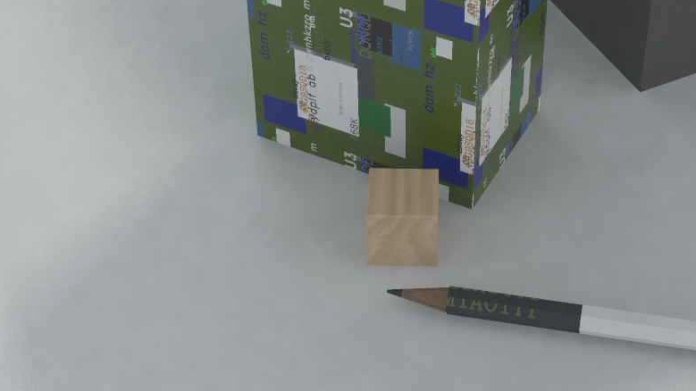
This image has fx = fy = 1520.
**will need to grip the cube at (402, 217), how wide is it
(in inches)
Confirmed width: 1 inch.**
1 inch

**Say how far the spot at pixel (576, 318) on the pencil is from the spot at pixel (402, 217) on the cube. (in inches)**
2.8 inches

